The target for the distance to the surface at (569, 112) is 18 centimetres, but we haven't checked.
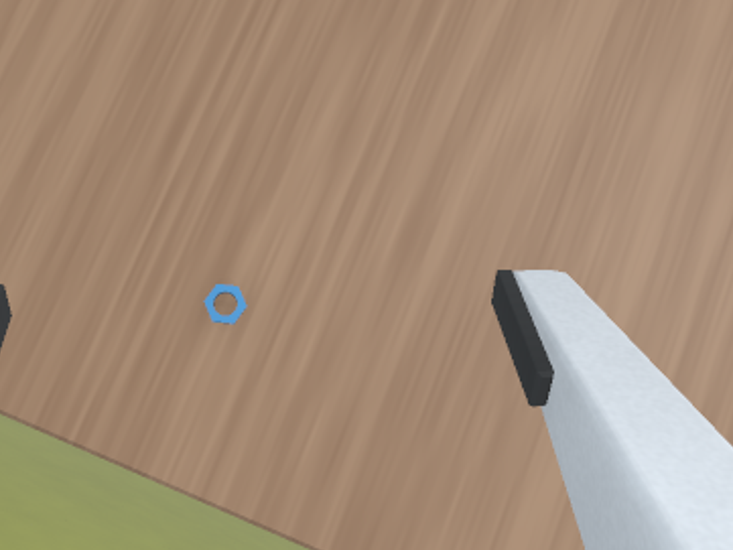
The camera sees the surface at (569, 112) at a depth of 40.2 centimetres.
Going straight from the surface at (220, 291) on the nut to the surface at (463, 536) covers 14.6 centimetres.
